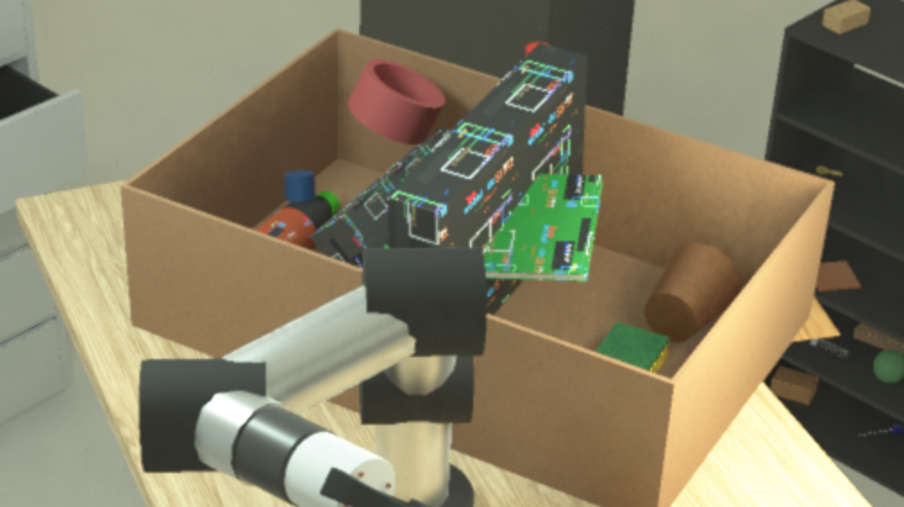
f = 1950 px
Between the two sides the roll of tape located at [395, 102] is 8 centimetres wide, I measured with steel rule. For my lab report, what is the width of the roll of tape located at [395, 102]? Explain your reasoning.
Real span = 8.0 cm (your figure)
So the width is 8.0 cm.
